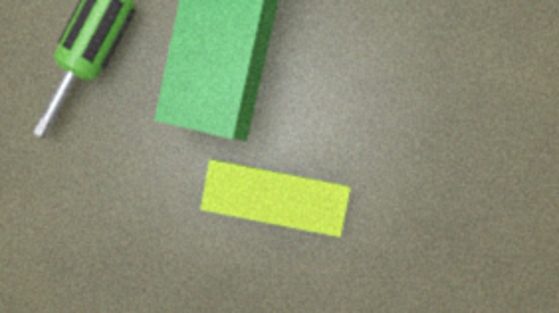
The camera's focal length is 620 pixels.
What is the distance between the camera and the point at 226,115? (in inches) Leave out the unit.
11.8

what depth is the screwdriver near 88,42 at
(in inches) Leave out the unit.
13.4

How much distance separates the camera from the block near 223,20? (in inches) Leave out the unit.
11.8

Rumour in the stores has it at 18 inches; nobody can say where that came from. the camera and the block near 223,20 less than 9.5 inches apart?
no

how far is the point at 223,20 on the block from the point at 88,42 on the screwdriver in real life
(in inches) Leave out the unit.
3.3

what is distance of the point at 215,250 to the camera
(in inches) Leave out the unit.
14.2

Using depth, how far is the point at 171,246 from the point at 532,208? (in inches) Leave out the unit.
8.3

